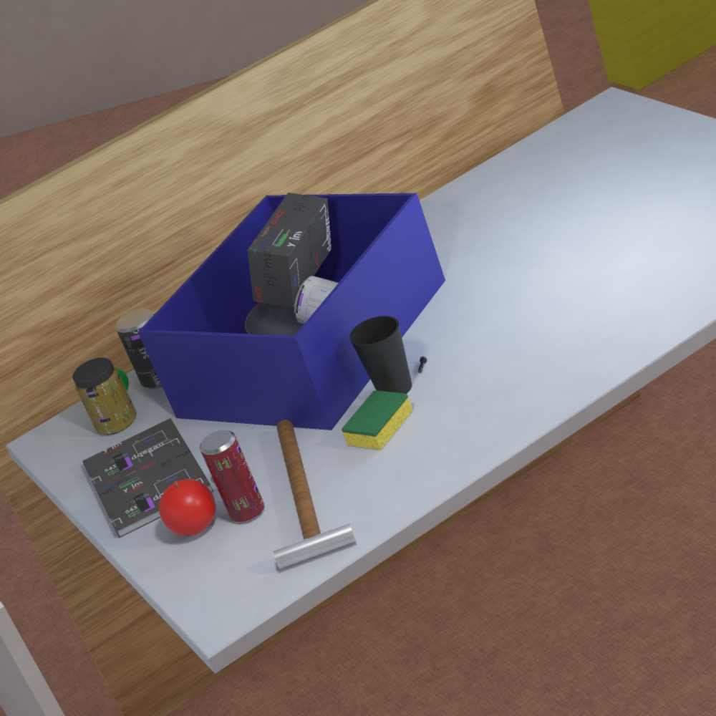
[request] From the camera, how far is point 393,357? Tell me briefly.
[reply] 8.3 ft from the camera.
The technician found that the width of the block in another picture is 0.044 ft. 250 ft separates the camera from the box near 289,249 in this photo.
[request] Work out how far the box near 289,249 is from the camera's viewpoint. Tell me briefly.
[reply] That 250 ft doesn't fit this picture. I'd estimate 8.5 ft.
